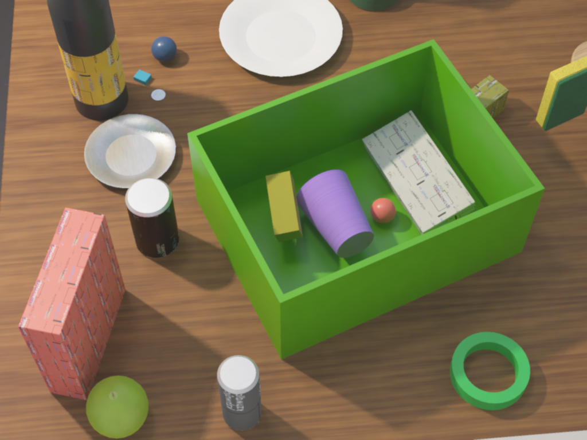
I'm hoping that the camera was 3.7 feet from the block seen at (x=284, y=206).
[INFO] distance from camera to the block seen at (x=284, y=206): 5 feet
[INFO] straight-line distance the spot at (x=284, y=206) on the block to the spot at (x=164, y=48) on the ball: 1.3 feet
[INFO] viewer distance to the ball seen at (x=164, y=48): 5.7 feet
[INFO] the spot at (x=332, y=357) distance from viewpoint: 4.9 feet
